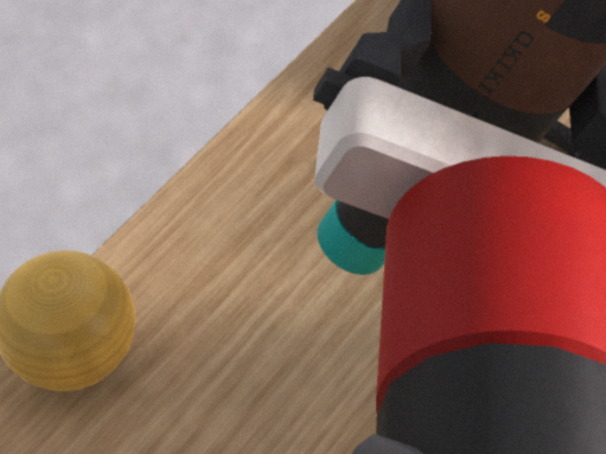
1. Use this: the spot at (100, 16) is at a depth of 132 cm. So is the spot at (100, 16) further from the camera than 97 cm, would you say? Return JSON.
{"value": true}
